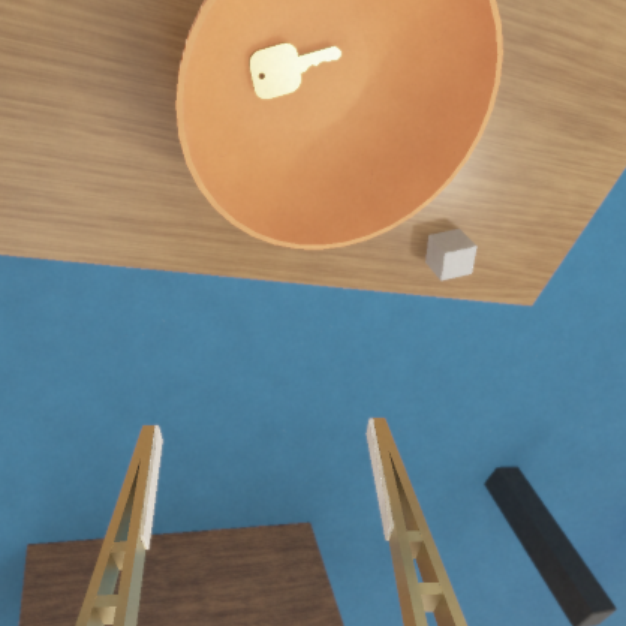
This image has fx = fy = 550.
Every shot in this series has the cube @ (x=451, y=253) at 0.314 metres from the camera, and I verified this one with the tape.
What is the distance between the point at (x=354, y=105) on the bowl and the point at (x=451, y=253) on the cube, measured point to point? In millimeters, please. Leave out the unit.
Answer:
104
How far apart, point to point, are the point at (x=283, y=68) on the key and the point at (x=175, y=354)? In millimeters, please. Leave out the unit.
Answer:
804
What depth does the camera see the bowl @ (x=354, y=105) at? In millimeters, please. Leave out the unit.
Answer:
256
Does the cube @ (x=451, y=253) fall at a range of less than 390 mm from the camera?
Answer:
yep
